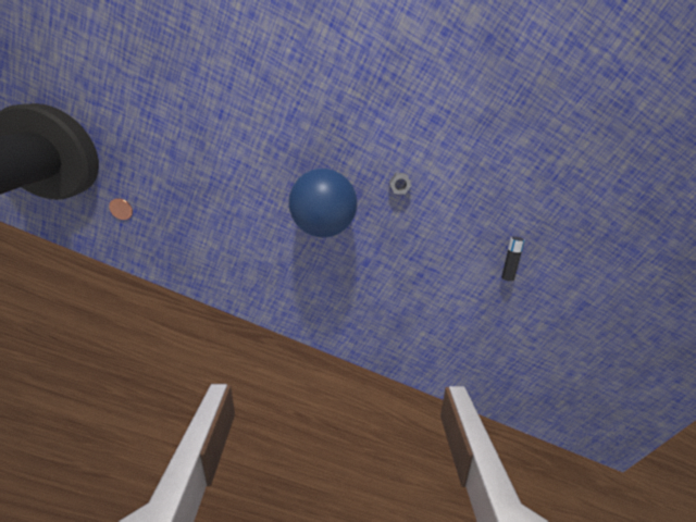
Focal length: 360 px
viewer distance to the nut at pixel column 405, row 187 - 14.5 inches.
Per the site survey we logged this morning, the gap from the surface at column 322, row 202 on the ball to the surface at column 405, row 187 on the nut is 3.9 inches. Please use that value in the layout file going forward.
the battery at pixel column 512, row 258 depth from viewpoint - 15.6 inches.
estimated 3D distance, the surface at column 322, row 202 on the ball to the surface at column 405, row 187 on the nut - 3.9 inches.
